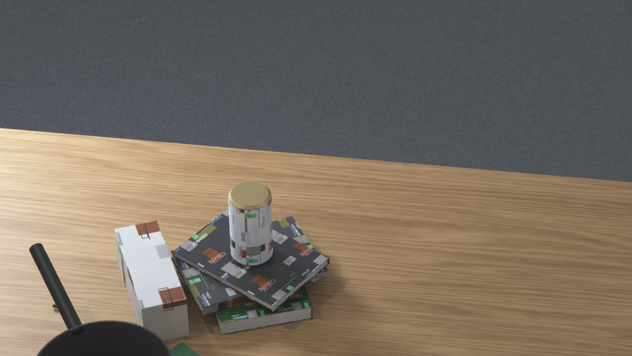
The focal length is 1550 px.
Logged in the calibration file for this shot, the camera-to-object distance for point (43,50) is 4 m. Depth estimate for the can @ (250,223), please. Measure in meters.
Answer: 2.1 m
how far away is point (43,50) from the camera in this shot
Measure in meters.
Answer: 4 m
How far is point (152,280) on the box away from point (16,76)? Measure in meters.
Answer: 2 m
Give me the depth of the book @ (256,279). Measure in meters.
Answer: 2.1 m
